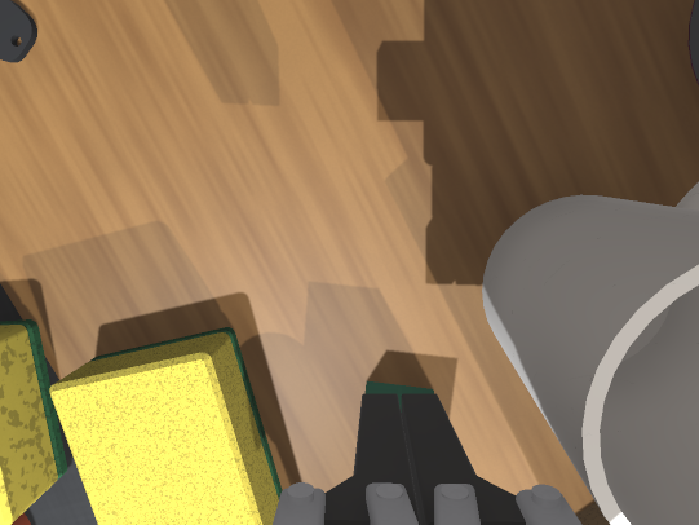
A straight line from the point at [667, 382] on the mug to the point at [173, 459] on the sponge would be 0.169 meters long.
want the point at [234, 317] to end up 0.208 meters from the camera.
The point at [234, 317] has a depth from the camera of 0.213 meters.
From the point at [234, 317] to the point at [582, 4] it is 0.167 meters.
